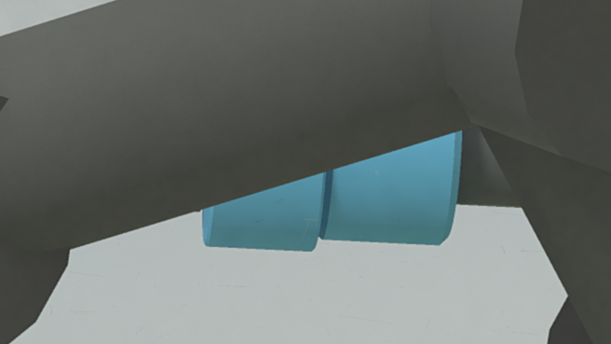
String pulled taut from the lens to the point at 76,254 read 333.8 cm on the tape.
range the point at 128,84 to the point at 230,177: 3.5 cm
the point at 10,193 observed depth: 95.1 cm
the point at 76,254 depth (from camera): 333.8 cm
